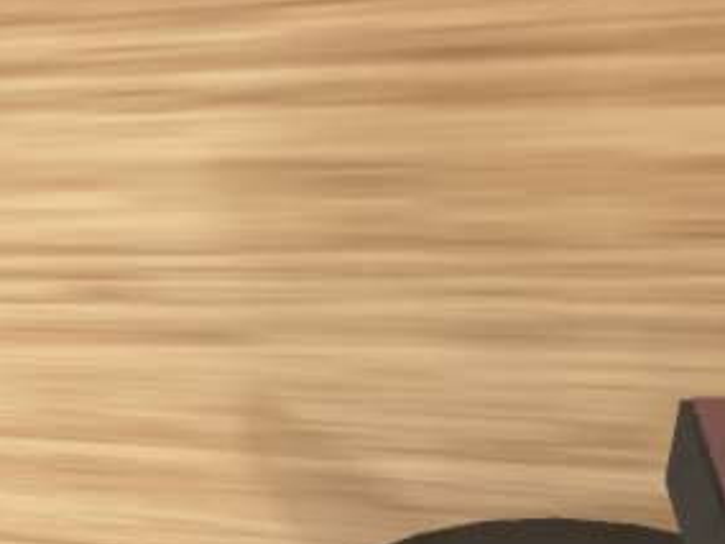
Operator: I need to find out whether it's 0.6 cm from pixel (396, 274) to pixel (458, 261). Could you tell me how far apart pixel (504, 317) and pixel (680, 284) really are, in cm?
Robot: Approx. 1.9 cm
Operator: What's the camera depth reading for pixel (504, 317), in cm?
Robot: Approx. 12 cm
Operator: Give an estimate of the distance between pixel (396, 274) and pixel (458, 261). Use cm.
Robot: Approx. 0.7 cm
